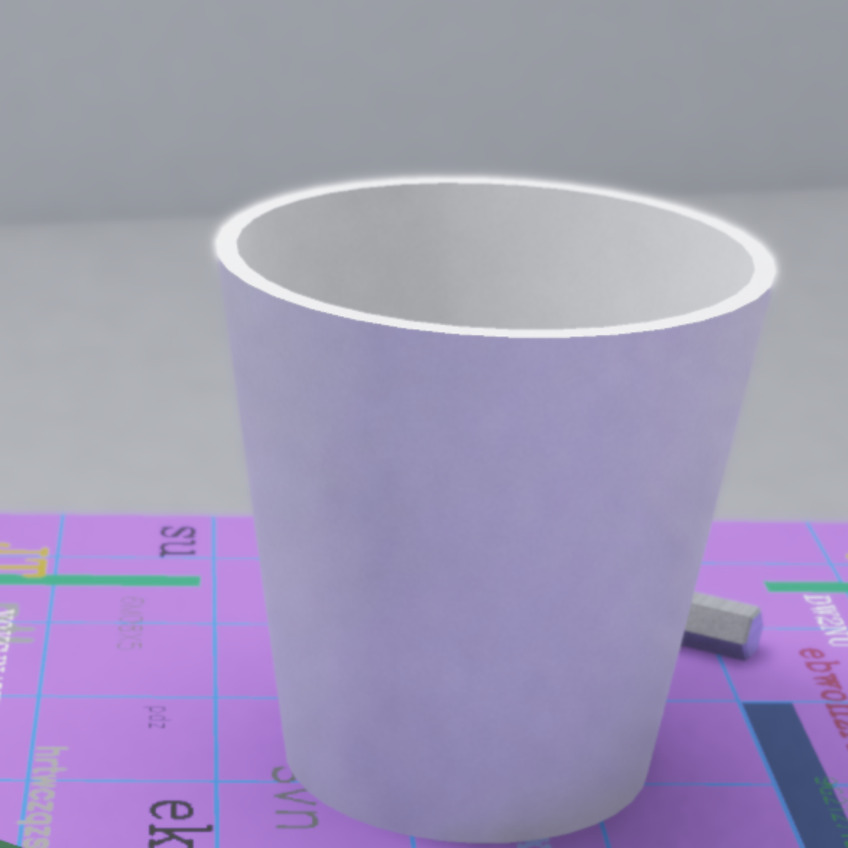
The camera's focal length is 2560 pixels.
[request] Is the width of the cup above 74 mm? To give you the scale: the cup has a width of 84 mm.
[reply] Yes.
